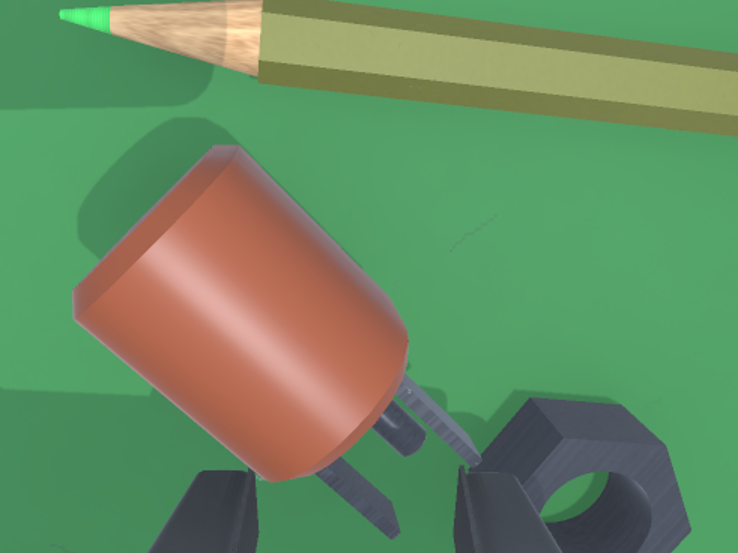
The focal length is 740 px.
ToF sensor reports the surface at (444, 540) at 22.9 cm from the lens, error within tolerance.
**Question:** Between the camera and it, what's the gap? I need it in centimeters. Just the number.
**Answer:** 22.9

